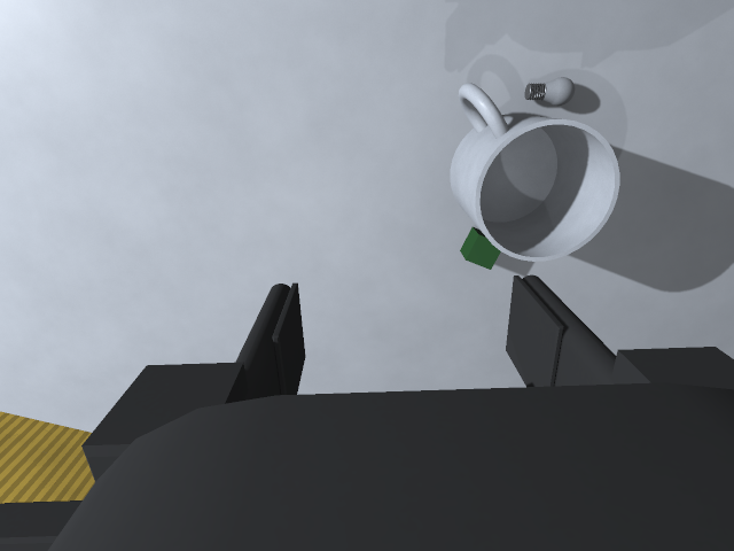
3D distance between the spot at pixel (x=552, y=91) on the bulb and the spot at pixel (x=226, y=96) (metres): 0.25
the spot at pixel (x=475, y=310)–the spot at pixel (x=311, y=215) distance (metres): 0.18
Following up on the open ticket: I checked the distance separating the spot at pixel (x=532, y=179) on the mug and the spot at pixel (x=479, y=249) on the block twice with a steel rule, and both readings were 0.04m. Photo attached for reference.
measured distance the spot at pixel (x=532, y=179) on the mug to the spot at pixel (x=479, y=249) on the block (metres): 0.04
